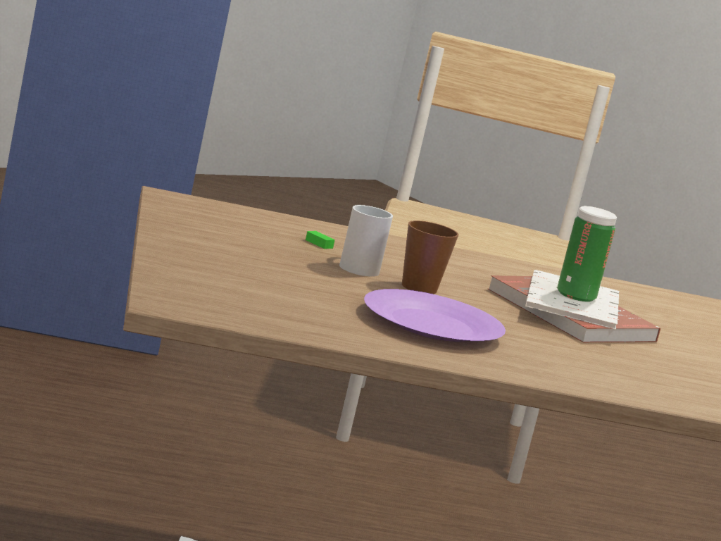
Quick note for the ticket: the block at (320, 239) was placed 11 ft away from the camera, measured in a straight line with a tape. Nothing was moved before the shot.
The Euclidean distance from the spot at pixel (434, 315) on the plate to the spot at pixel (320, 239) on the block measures 1.2 ft.
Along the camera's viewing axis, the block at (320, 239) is 11 ft out.
